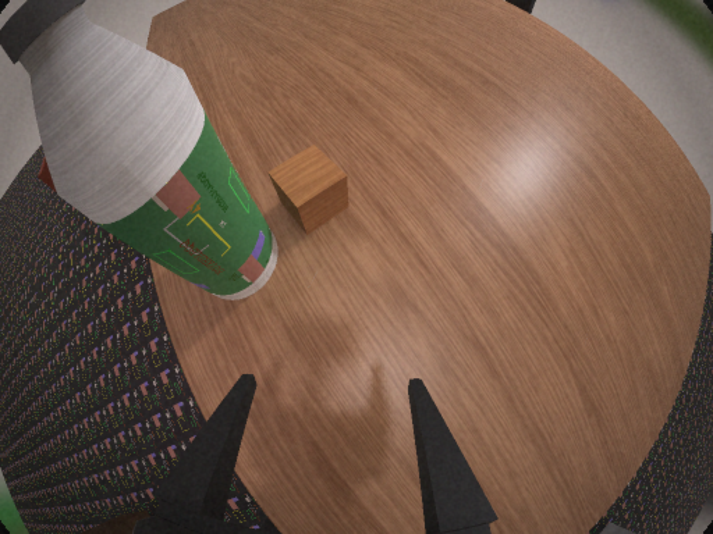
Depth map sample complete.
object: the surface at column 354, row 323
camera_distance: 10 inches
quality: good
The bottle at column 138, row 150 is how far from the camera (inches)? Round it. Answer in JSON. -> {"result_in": 3}
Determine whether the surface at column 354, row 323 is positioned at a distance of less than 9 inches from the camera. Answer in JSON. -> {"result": false}
